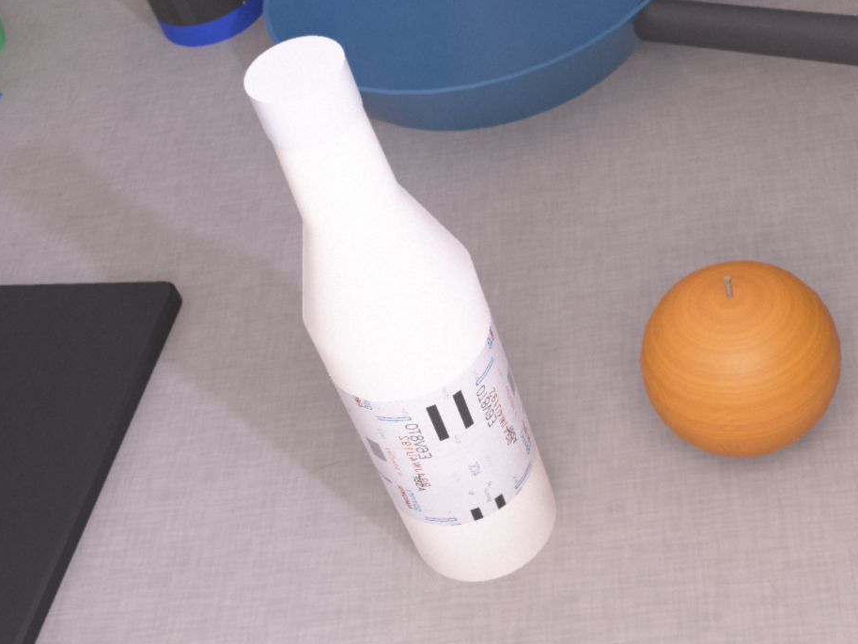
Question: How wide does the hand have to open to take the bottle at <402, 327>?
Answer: 0.058 m

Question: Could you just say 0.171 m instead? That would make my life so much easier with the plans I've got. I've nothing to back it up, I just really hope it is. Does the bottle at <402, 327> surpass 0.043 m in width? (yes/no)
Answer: yes

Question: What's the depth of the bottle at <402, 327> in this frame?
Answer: 0.445 m

